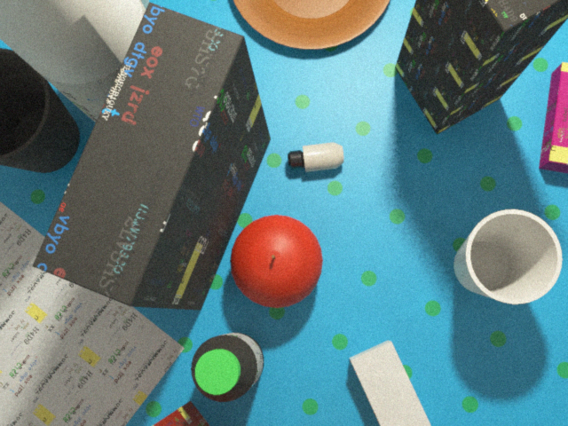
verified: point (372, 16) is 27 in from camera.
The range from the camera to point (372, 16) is 27 in.
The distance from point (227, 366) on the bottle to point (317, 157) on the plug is 8.9 in.
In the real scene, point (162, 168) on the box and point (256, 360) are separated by 8.9 in, point to point.
